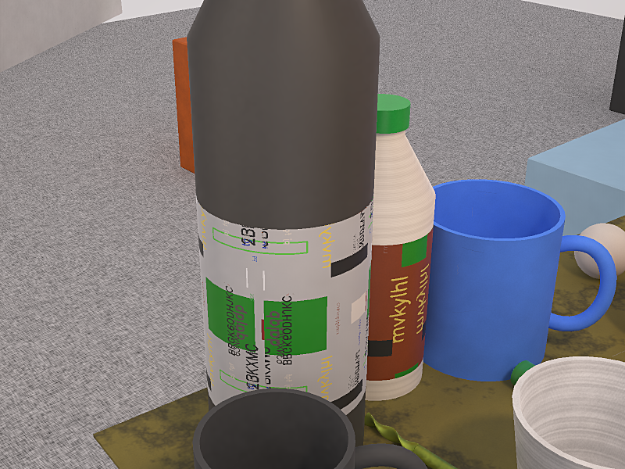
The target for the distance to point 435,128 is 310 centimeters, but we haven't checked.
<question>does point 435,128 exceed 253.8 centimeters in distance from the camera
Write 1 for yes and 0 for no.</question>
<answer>1</answer>
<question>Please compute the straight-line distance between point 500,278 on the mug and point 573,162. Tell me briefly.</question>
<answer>A straight line from point 500,278 on the mug to point 573,162 would be 208.1 centimeters long.</answer>
